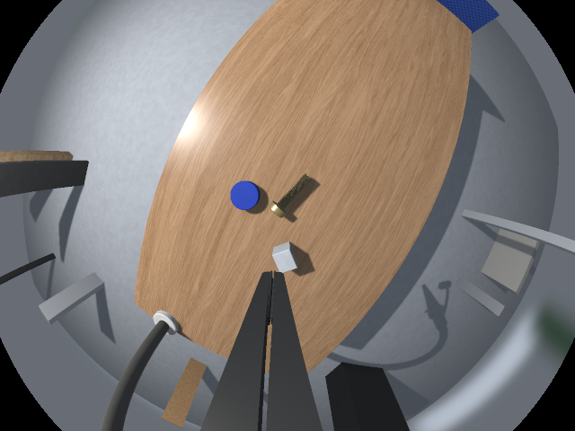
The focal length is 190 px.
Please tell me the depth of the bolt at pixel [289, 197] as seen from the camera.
37.9 centimetres
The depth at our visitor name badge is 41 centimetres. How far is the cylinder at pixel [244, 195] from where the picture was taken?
38.3 centimetres
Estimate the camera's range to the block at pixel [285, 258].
37.6 centimetres
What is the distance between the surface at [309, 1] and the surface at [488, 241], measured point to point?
218 centimetres
